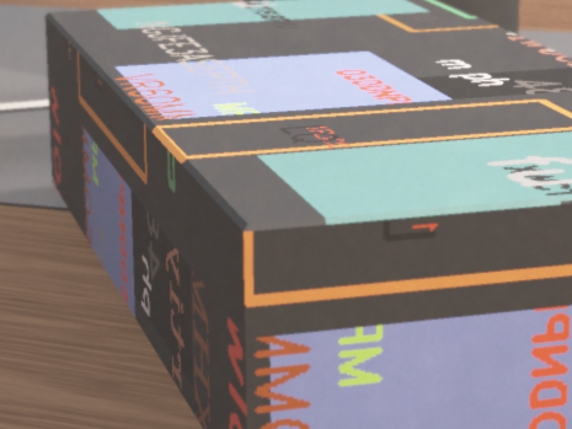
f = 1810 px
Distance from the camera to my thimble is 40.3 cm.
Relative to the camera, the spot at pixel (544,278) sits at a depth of 25.2 cm.
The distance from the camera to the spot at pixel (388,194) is 25.2 cm.
